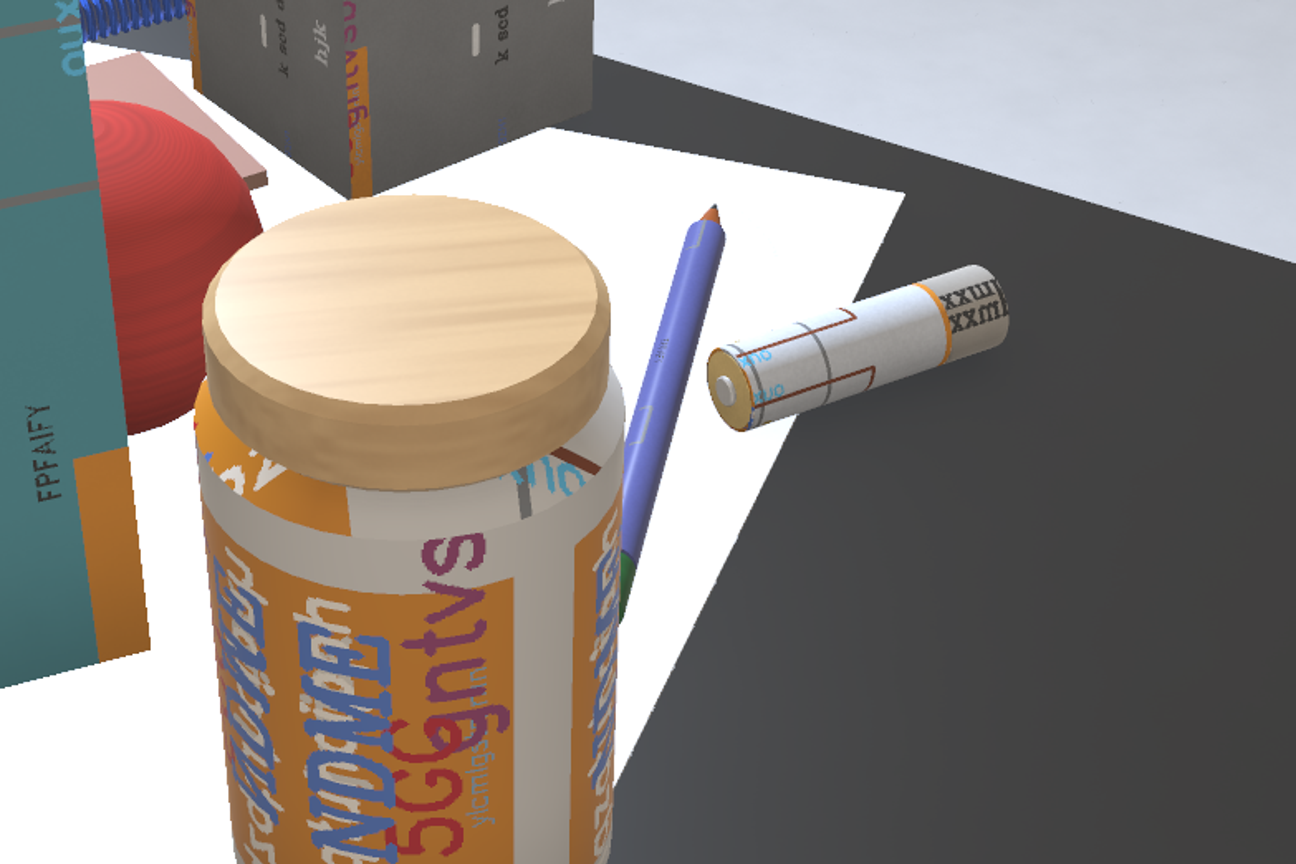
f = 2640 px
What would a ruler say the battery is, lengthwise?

Approximately 6.9 centimeters.

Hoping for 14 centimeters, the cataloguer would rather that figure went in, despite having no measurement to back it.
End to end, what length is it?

Approximately 6.9 centimeters.

